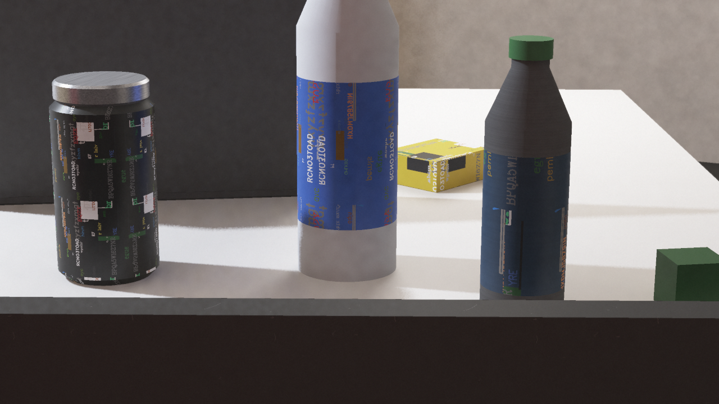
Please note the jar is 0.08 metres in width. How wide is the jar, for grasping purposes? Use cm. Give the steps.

Real size = 8.0 cm (from the question)
Answer: 8.0 cm
